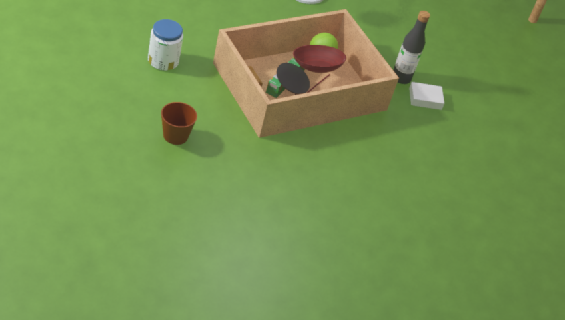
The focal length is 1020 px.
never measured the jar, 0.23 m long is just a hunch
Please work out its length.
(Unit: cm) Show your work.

Depth: about 272.4 cm
Endpoints: (162, 69), (169, 19)
Apparent span = sqrt((169 - 162)^2 + (69 - 19)^2) = 50 px
Real span = depth * apparent span / focal length = 272.4 * 50 / 1020 = 13.4 cm
